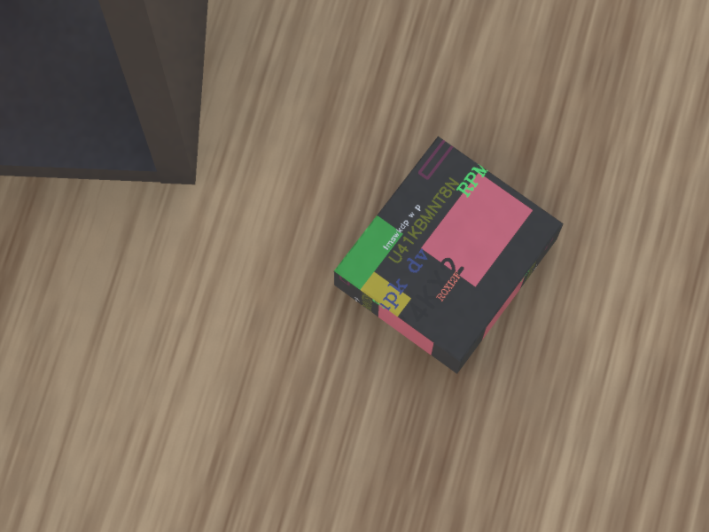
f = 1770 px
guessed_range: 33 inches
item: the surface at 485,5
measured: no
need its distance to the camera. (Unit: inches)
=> 34
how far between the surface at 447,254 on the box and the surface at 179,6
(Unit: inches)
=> 7
